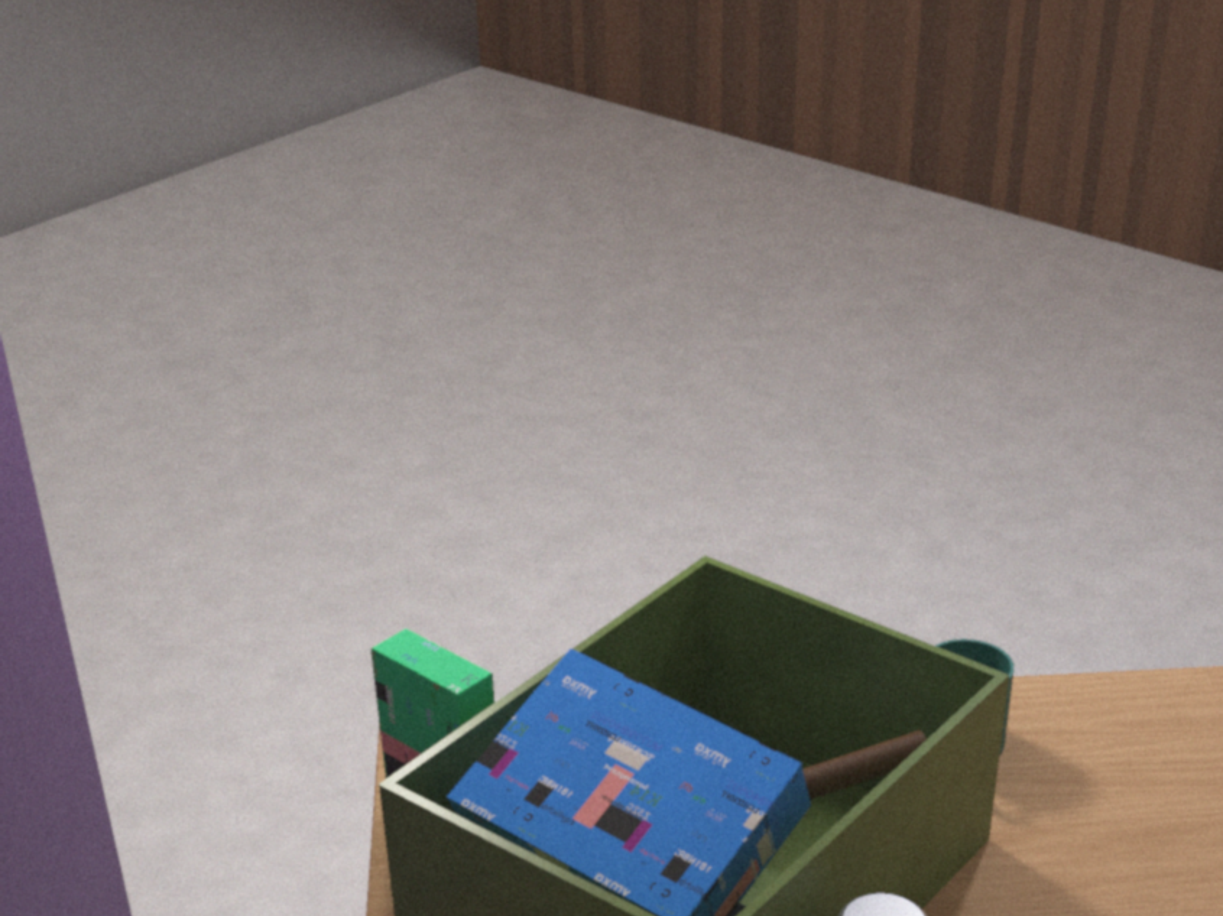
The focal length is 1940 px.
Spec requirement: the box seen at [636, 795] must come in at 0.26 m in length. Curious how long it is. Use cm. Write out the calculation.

Depth ~ 142.4 cm
Opposite edges: (506, 726), (768, 860)
Size in the image = sqrt((768 - 506)**2 + (860 - 726)**2) = 294 px
Real size = depth * size in the image / focal length = 142.4 * 294 / 1940 = 21.6 cm
